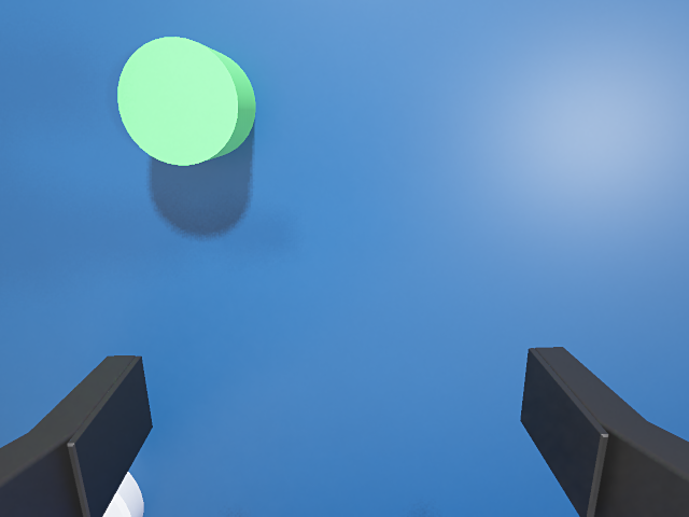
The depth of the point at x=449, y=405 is 29.3 cm.
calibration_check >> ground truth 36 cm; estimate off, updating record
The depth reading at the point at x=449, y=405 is 36 cm.
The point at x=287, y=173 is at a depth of 31.1 cm.
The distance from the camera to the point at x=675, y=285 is 33 cm.
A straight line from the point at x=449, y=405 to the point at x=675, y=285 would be 17.4 cm long.
